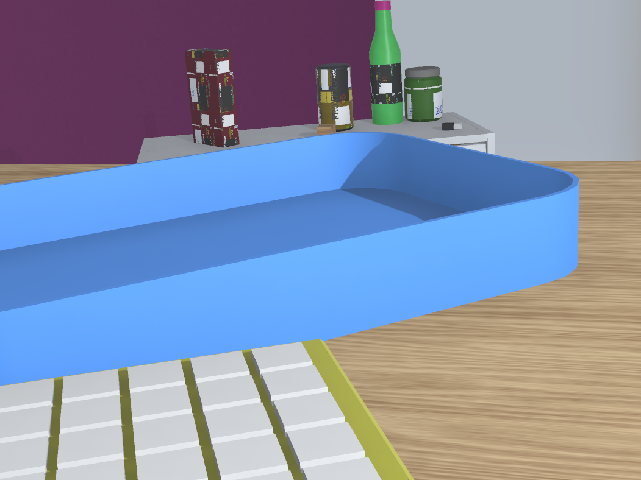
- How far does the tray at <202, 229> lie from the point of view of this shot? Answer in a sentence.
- I'd estimate 0.486 meters.
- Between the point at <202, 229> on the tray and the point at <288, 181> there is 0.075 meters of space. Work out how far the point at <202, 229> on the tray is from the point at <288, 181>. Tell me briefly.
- 0.075 meters
